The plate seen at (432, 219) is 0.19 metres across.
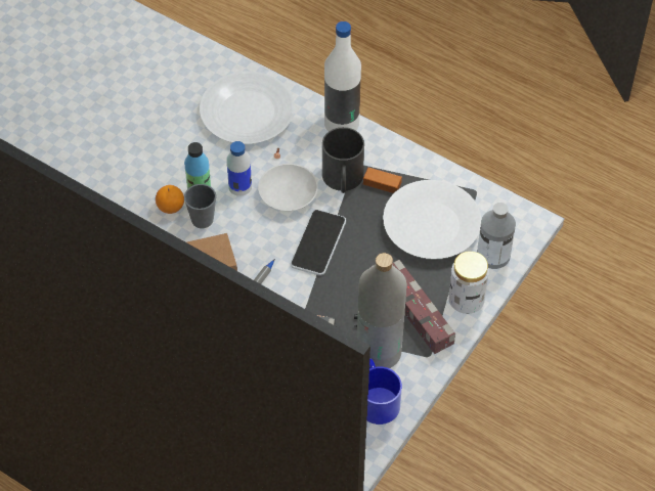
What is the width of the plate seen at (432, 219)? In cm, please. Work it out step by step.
Physical size ≈ 19.0 cm, as given
So the width is 19.0 cm.
